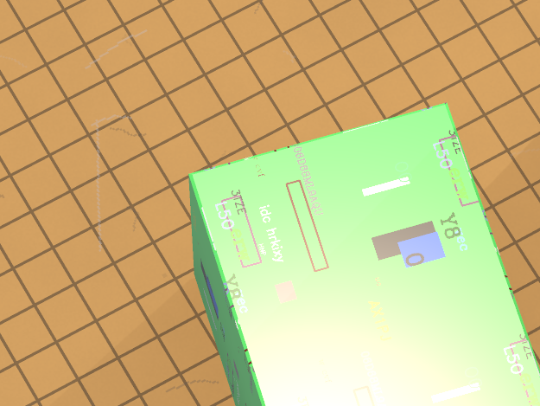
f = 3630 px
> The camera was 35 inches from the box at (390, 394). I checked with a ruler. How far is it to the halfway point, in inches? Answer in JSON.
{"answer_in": 17.5}
